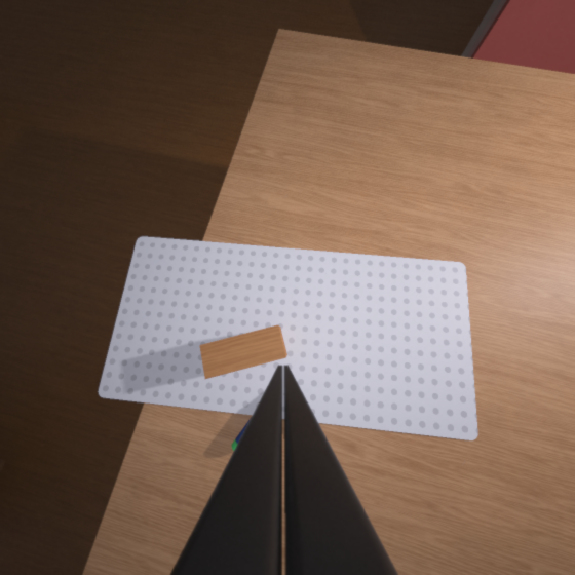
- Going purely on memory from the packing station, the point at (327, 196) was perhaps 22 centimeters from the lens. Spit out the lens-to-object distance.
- The point at (327, 196) has a depth from the camera of 36.9 centimeters.
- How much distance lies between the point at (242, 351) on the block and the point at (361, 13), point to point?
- Straight-line distance, the point at (242, 351) on the block to the point at (361, 13): 249.5 centimeters.
